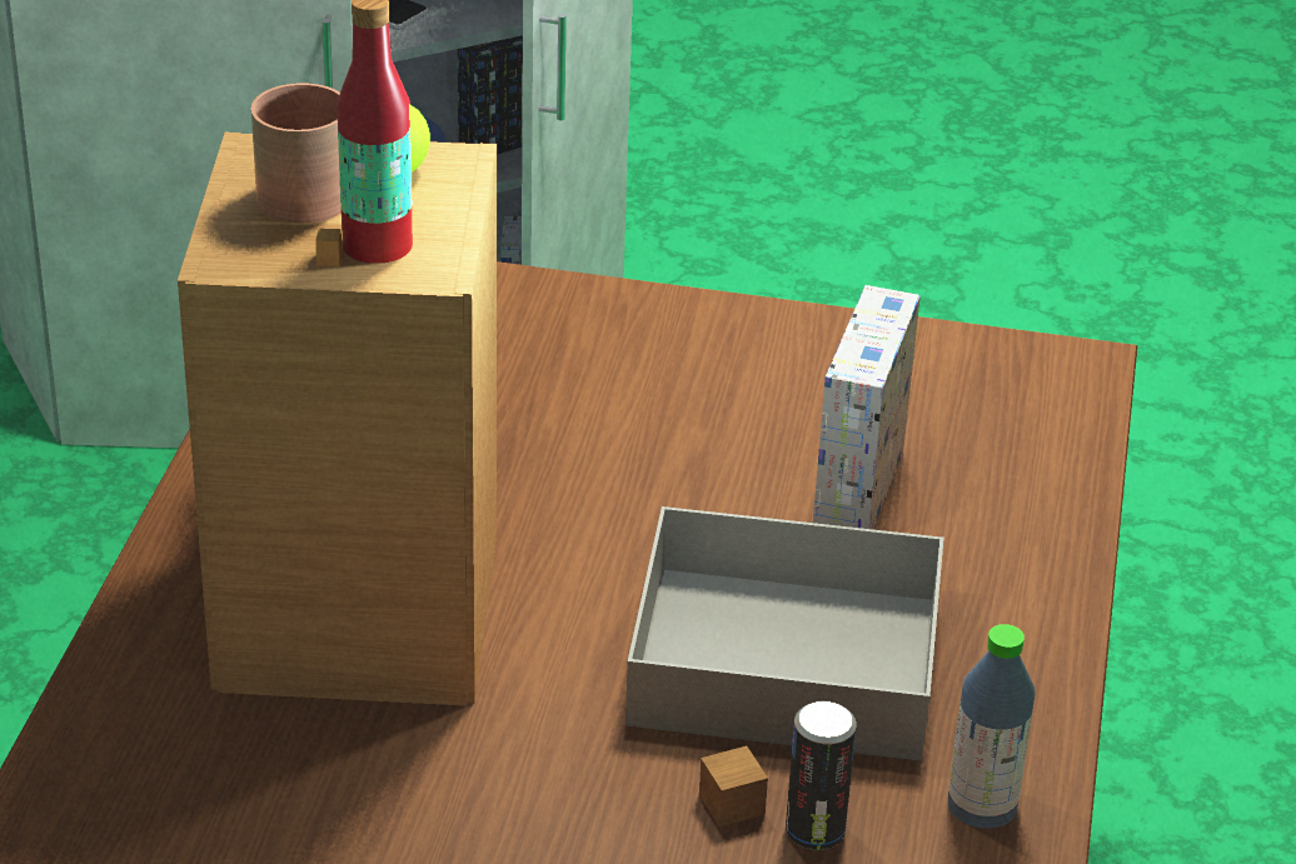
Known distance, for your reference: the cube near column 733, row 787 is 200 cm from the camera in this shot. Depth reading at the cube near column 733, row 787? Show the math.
Depth = 200.0 cm (from the question)
No estimate is needed, so the answer is 200.0 cm.
